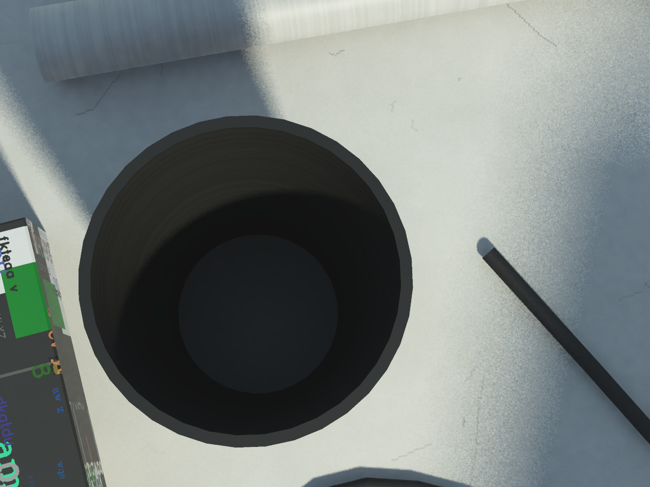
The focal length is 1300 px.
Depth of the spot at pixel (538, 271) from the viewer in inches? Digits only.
17.2

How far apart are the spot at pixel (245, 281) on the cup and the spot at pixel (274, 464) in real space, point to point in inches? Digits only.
2.4

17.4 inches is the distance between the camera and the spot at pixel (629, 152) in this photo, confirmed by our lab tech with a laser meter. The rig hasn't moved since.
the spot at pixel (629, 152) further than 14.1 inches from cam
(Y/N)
Y

